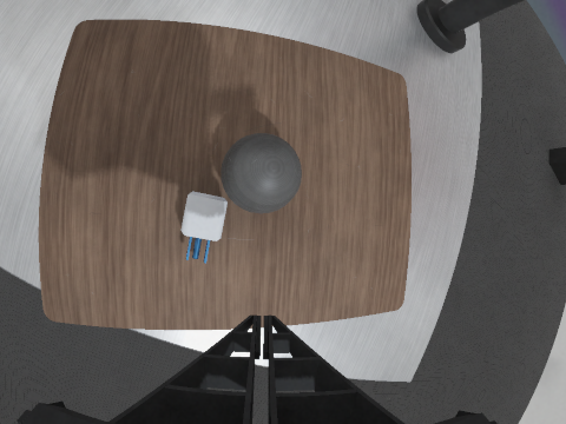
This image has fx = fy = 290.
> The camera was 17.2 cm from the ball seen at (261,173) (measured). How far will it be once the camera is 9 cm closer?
8.2 cm.
